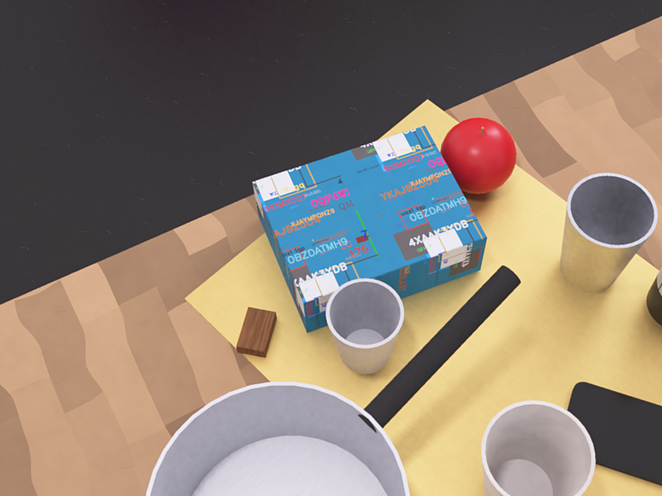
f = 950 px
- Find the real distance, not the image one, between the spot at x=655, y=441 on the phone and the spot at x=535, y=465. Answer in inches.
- about 4.3 inches
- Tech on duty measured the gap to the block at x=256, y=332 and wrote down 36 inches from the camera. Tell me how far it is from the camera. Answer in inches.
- 36 inches
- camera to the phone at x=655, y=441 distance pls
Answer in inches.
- about 33.6 inches
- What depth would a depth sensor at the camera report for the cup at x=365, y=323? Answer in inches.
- about 36.1 inches
